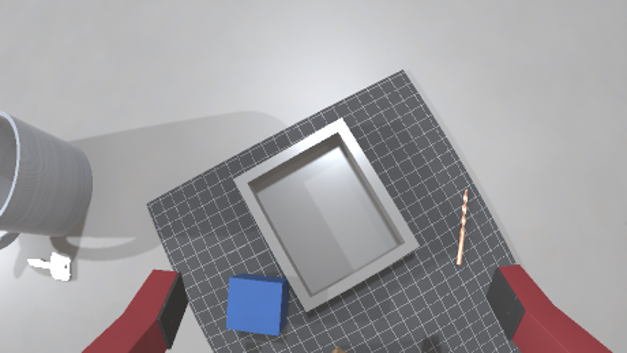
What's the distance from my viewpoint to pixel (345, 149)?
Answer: 24.4 centimeters
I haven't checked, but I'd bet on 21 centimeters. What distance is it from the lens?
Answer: 24.4 centimeters
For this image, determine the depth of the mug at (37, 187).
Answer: 19.7 centimeters
